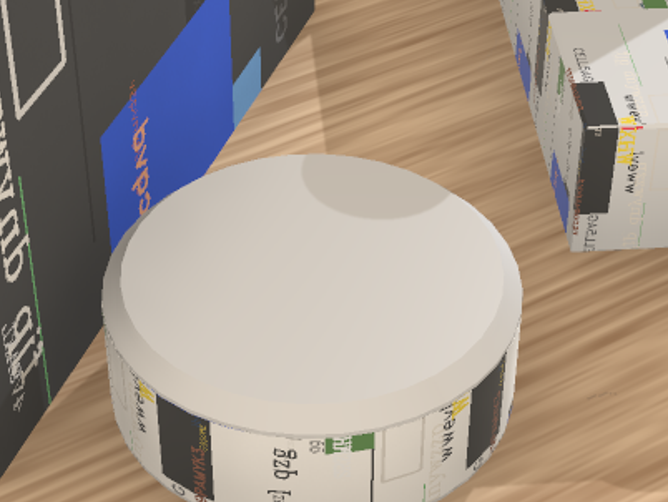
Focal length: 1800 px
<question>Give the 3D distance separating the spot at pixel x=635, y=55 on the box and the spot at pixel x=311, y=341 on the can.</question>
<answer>Roughly 12.2 cm in a straight line.</answer>
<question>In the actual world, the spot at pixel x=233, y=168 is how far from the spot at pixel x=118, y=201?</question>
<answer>~2.7 cm</answer>
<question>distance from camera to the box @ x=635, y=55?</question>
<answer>It's about 41.9 cm away.</answer>
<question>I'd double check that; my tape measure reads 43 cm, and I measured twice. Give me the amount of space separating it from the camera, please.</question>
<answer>It's 43 cm.</answer>
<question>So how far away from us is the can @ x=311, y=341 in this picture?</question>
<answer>The depth is 35.5 cm.</answer>
